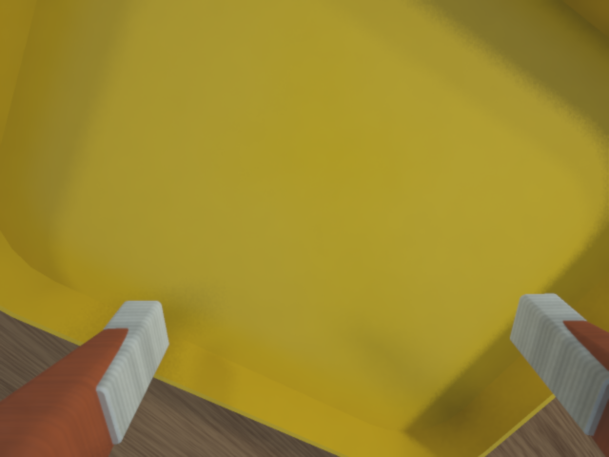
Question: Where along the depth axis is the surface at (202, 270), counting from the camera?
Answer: 18.3 cm

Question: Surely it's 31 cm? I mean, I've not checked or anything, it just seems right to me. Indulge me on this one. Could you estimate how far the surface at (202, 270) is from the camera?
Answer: 18.3 cm

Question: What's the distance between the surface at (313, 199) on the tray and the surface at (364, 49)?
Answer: 6.4 cm

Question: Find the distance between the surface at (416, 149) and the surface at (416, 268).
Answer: 5.9 cm

